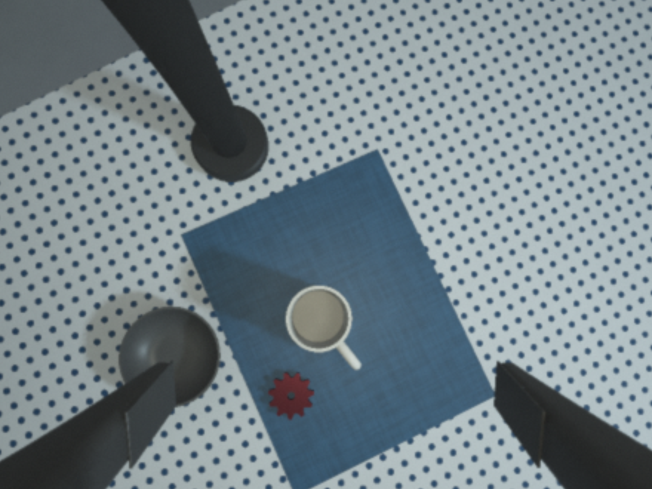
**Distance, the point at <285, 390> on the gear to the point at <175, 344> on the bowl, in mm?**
136

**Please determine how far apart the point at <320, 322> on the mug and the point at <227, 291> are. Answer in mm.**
116

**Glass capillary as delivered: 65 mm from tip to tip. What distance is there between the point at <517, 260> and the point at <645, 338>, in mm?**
182

